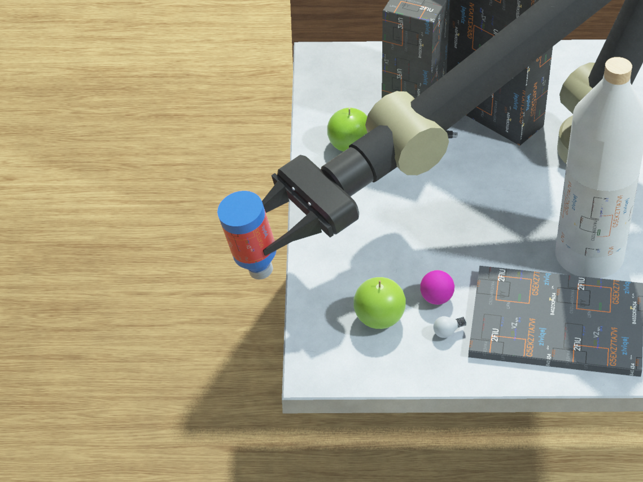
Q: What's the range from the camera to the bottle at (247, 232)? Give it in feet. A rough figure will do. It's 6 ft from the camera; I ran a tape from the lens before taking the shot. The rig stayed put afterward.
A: That's 6 ft.
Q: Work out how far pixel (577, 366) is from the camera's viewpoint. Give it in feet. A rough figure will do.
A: It's 6 ft away.
